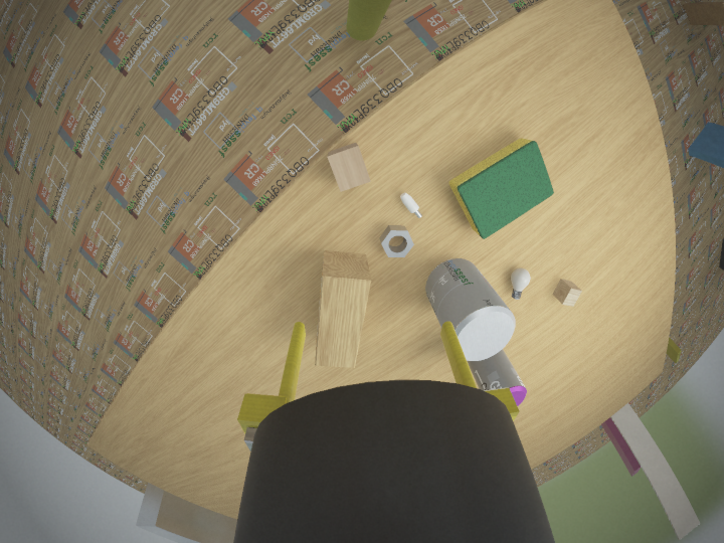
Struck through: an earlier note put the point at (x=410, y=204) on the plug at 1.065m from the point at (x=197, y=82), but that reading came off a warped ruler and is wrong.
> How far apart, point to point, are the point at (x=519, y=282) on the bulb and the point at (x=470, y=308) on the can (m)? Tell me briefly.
Around 0.133m, point to point.
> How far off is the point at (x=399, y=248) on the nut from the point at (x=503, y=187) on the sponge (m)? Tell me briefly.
roughly 0.135m
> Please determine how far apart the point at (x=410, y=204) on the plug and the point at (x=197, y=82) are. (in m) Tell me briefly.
Straight line: 0.846m.
